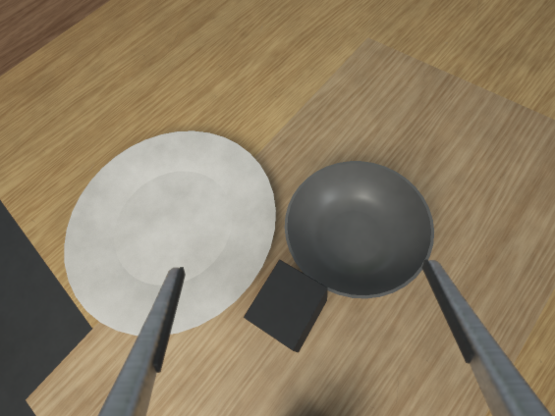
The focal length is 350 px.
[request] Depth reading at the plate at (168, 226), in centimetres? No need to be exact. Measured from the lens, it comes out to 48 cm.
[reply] I'll go with the given 48 cm.
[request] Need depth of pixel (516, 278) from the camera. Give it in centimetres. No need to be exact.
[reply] That's 40 cm.
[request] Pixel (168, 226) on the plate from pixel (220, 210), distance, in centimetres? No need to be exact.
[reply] 7 cm
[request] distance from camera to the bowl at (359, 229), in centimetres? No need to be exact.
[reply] The camera is 45 cm from the bowl at (359, 229).
